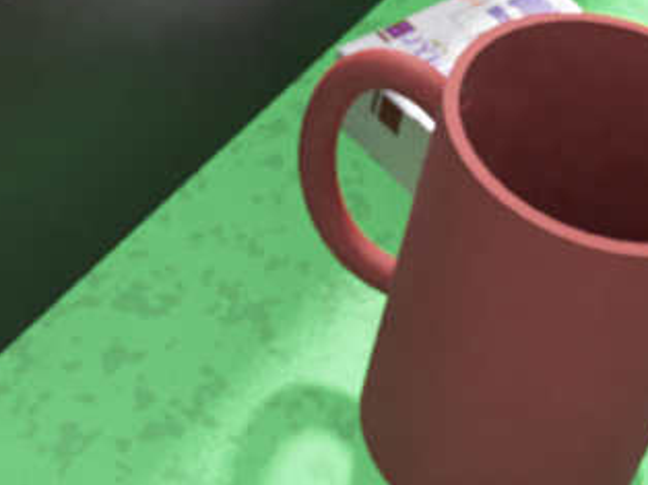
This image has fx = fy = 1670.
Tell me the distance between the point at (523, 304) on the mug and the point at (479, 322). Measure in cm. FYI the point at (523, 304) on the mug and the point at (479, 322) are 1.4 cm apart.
1.4 cm
